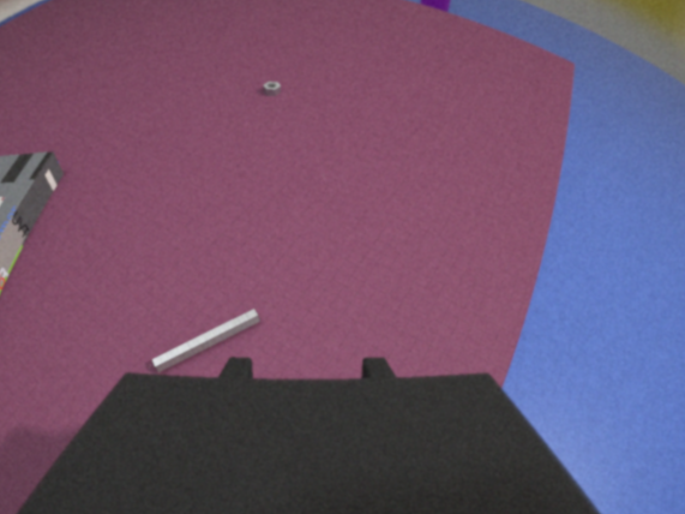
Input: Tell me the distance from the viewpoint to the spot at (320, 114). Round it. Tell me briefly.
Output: Around 0.39 m.
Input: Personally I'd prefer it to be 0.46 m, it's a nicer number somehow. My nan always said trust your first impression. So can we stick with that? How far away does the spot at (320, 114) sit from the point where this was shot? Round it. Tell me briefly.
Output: That's 0.39 m.
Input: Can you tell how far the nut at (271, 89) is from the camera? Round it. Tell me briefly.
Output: I'd say 0.4 m.
